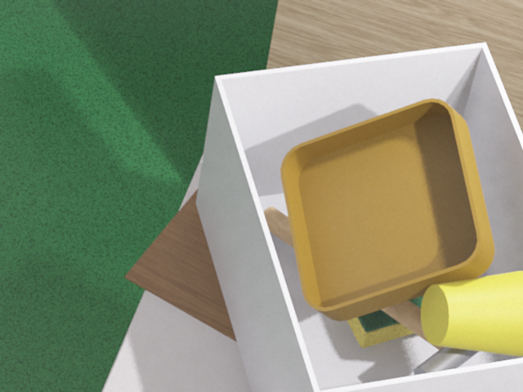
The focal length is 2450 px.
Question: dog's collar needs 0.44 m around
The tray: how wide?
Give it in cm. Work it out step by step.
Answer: Depth ≈ 252.6 cm
Endpoints: (293, 240), (479, 179)
Span in the image = √((479 - 293)² + (240 - 179)²) = 196 px
Real span = depth × span in the image / focal length = 252.6 × 196 / 2450 = 20.2 cm
